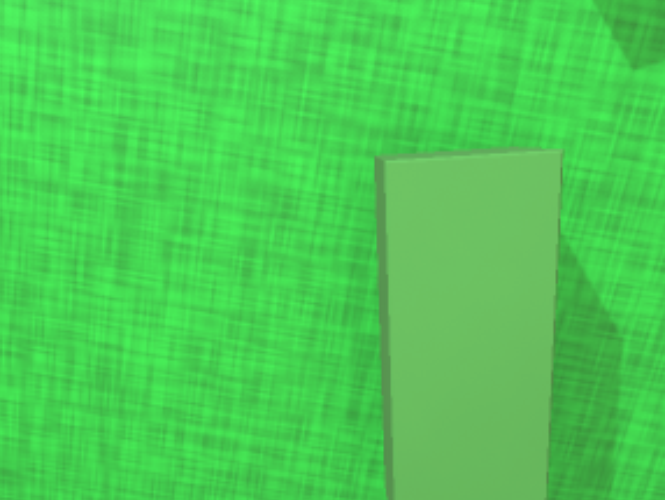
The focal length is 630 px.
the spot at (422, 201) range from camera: 20 cm
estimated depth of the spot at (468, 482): 21.6 cm
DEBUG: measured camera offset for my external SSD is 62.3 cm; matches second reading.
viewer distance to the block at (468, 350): 20.8 cm
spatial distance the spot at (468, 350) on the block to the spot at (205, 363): 11.9 cm
